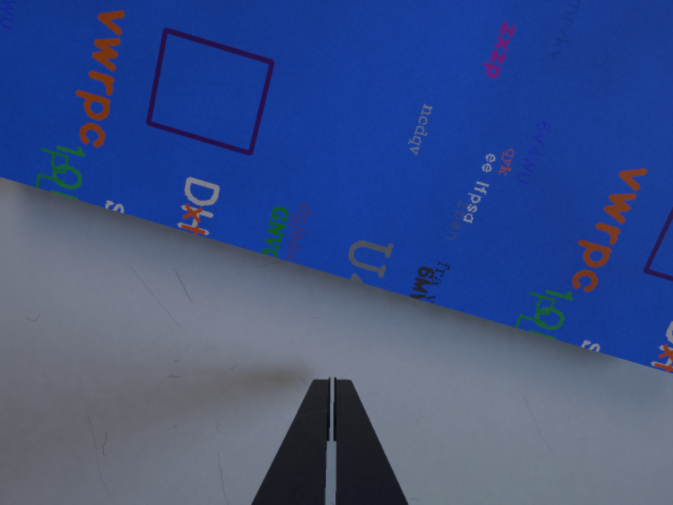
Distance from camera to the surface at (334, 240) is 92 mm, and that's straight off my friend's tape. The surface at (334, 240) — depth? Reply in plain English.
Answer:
The stated value is 92 mm.
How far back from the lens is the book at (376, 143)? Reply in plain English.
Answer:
87 mm.
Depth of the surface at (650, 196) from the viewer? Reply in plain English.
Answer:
The camera is 87 mm from the surface at (650, 196).
